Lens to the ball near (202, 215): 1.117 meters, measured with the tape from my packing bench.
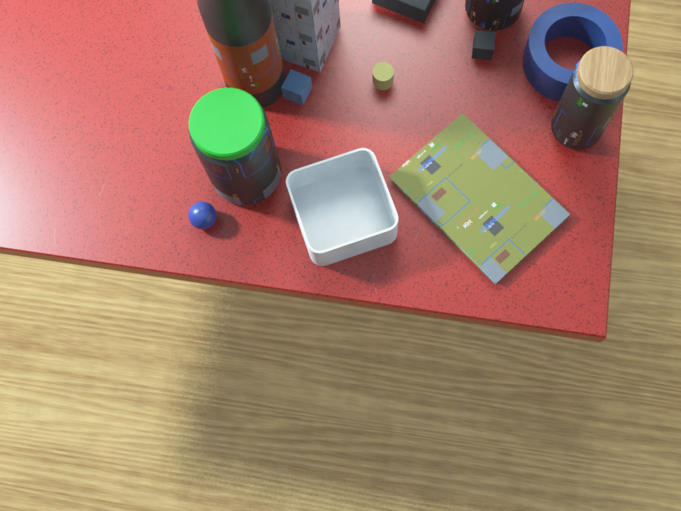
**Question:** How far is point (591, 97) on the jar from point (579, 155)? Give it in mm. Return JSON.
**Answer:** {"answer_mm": 148}

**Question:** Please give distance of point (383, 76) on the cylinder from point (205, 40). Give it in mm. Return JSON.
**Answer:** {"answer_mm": 273}

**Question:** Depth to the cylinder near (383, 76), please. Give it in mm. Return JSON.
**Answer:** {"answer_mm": 1177}

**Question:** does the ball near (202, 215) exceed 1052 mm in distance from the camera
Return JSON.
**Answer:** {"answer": true}

